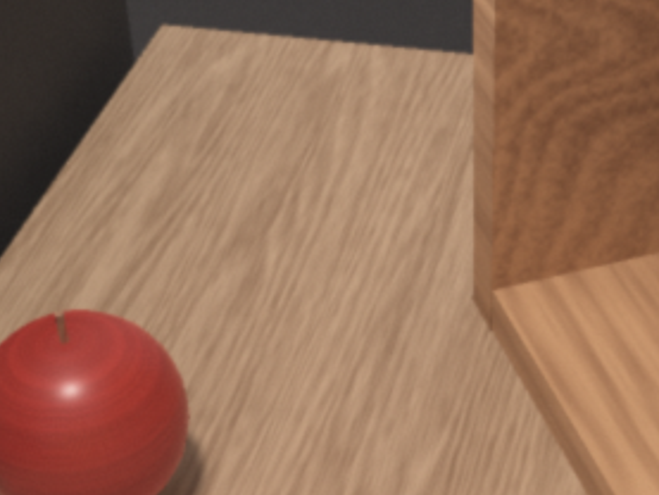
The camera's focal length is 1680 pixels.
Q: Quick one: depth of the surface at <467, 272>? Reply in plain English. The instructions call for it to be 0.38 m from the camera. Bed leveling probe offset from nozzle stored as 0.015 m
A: The scene depth at the surface at <467, 272> is 0.581 m.
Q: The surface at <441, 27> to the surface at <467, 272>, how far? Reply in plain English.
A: In the real scene, the surface at <441, 27> and the surface at <467, 272> are separated by 1.382 m, point to point.
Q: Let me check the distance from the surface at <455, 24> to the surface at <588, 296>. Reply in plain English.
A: As the crow flies, the surface at <455, 24> to the surface at <588, 296> is 1.426 m.
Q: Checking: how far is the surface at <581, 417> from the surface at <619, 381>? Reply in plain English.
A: Going straight from the surface at <581, 417> to the surface at <619, 381> covers 0.02 m.
